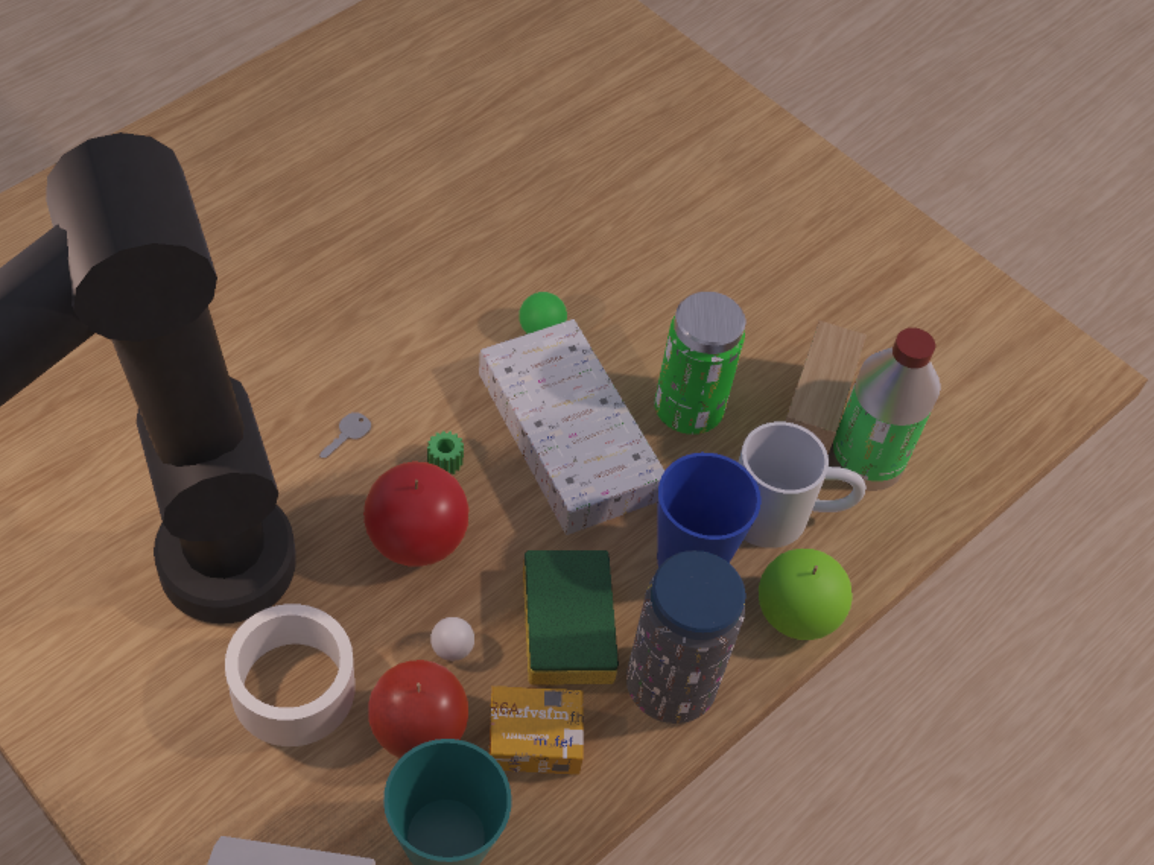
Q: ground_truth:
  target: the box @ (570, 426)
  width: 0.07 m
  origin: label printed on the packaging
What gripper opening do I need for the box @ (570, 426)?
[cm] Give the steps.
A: True size = 7.0 cm (given)
There's nothing to calculate: the width is 7.0 cm.
